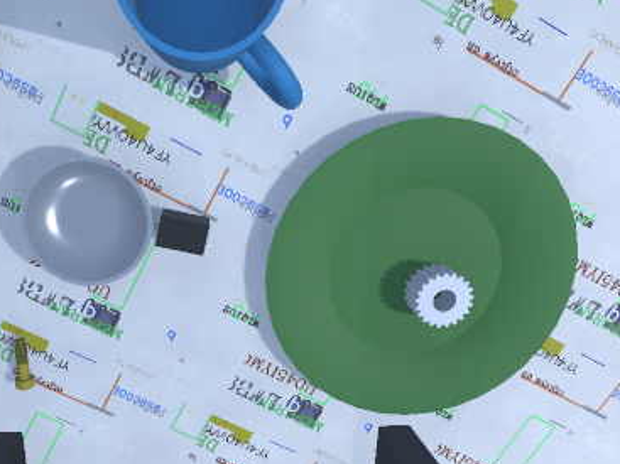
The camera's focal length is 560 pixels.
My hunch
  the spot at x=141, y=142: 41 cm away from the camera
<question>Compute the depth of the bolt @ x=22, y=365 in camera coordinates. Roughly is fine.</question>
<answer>34 cm.</answer>
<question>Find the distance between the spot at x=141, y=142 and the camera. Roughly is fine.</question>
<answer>34 cm.</answer>
